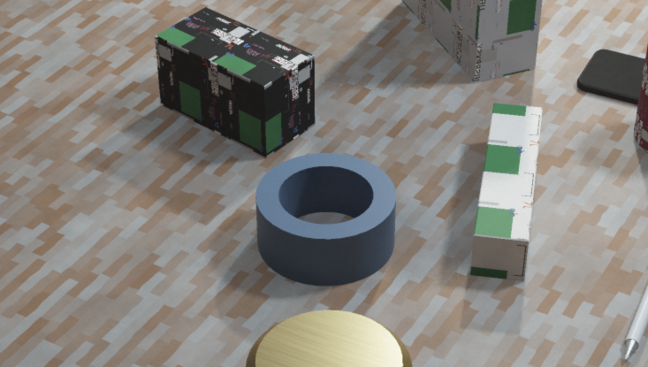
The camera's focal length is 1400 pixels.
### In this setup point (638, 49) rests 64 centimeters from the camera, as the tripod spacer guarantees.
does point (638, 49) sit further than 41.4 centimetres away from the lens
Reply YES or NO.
YES

